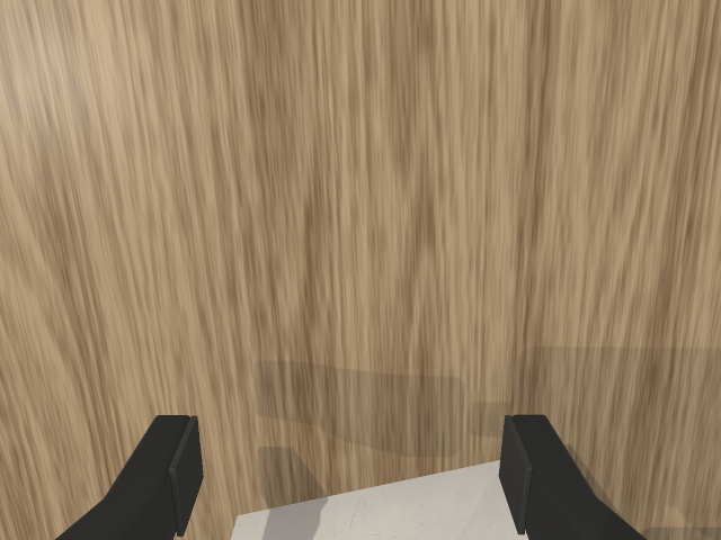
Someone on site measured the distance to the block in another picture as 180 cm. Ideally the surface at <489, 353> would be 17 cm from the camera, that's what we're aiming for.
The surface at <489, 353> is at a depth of 17.4 cm.
